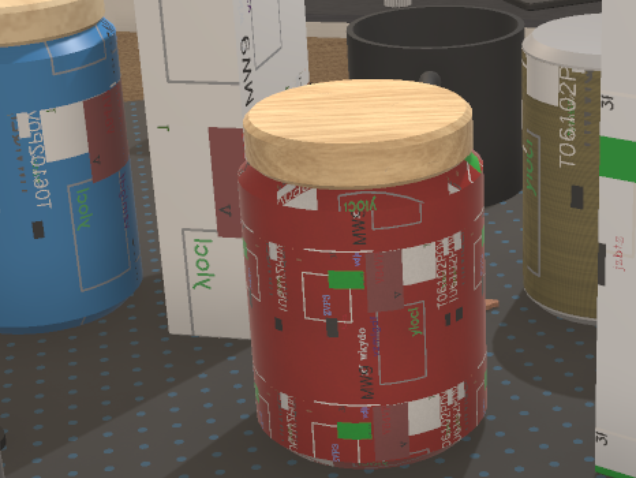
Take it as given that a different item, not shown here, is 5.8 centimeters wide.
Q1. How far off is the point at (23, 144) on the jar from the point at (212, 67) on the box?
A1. 8.1 centimeters

